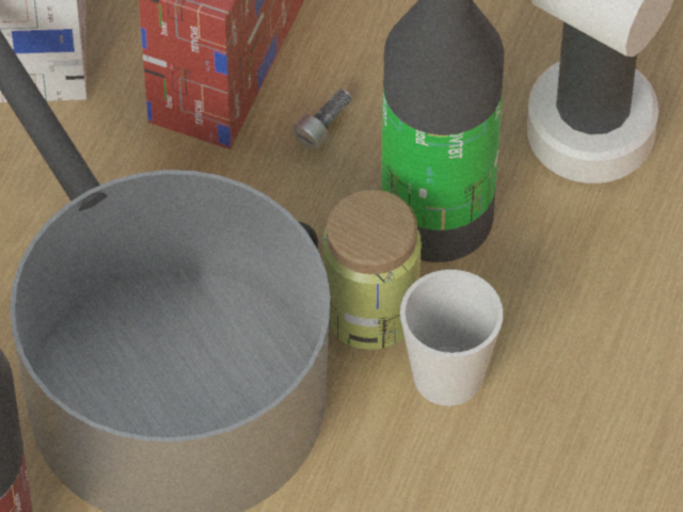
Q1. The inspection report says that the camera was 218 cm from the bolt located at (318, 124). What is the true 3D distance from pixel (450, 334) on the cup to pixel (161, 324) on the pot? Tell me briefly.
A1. Straight line: 17 cm.

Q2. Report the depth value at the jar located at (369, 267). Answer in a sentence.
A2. That's 204 cm.

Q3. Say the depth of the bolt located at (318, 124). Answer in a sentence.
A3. It's 218 cm.

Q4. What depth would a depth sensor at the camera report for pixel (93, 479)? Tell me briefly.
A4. 203 cm from the camera.

